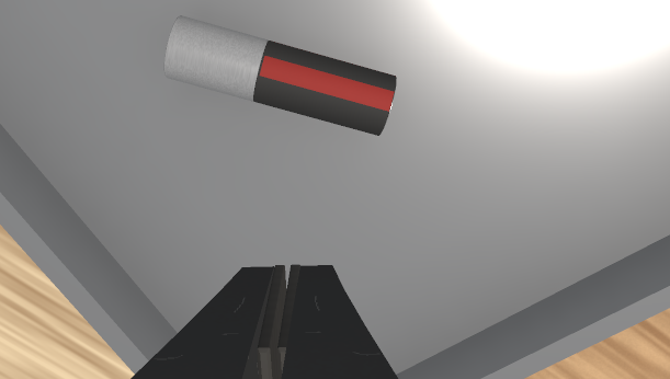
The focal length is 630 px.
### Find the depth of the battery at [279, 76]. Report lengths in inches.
Approximately 7 in

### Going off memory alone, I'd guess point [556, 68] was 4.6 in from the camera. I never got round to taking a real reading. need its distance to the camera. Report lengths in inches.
Approximately 7.6 in

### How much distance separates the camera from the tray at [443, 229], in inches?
Approximately 8.4 in

